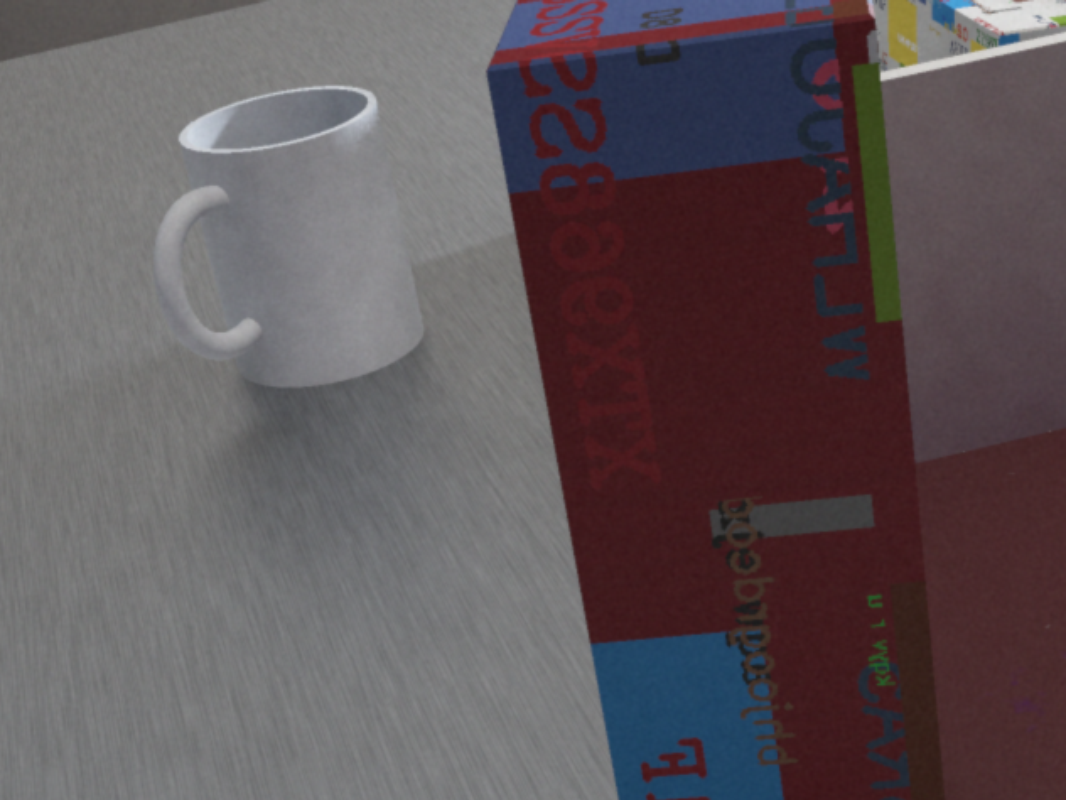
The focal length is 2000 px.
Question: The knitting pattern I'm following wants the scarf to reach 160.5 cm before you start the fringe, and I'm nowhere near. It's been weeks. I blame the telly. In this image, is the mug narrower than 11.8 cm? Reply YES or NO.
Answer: YES

